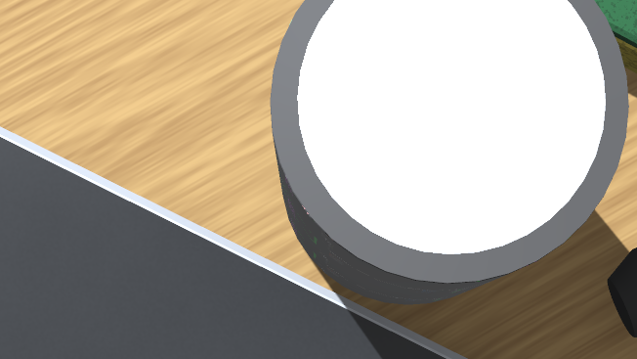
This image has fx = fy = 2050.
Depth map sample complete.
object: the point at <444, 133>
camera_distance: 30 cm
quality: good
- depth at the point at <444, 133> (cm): 30
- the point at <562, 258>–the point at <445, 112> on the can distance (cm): 13.9
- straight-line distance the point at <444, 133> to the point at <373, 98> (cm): 1.2
